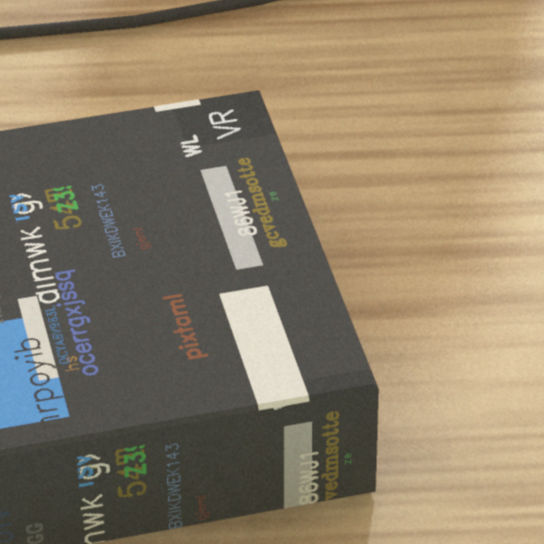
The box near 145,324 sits 20.1 in from the camera.
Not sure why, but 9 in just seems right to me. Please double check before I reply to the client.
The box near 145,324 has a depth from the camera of 20.1 in.
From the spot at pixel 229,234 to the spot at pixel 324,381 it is 1.8 in.
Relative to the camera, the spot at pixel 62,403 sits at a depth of 19.5 in.
